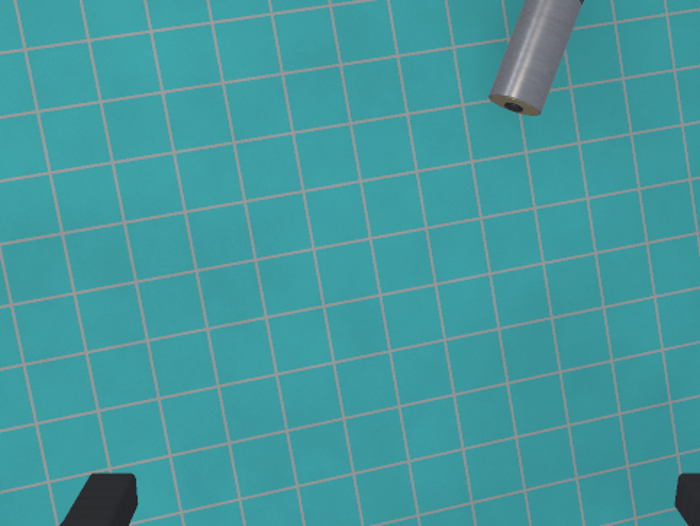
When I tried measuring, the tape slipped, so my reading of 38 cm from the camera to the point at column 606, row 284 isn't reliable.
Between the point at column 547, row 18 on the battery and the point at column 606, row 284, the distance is 11 cm.
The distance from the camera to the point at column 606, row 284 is 30.3 cm.
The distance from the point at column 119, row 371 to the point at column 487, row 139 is 16.8 cm.
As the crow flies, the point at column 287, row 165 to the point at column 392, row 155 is 4.1 cm.
